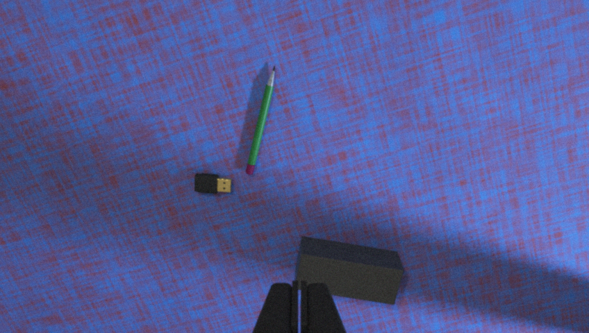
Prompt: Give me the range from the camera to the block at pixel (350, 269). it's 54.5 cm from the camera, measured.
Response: 54.5 cm

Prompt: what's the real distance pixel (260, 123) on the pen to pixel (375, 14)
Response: 16.4 cm

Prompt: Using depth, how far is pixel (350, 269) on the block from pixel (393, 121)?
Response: 17.1 cm

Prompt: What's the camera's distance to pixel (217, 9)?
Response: 49.8 cm

